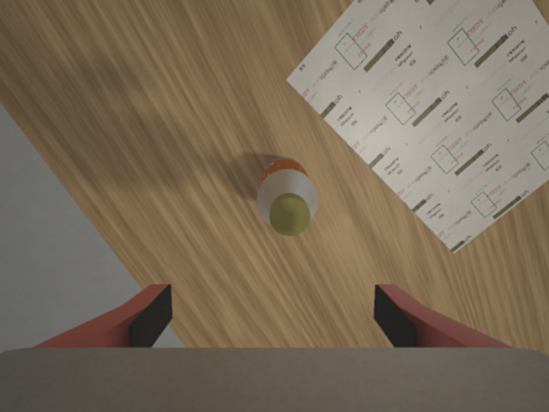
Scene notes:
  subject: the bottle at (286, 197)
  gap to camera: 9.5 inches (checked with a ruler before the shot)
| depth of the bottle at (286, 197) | 9.5 inches |
